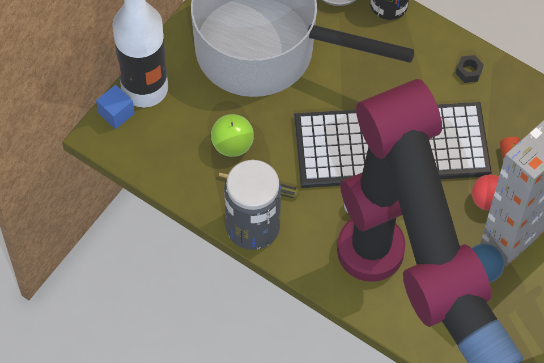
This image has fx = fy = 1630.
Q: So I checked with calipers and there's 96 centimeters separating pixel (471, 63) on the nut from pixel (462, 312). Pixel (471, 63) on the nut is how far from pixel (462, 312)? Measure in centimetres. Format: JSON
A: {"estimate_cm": 96}
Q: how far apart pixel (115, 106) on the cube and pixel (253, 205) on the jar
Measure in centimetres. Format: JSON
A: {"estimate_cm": 44}
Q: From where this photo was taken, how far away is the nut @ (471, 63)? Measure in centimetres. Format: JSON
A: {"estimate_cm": 352}
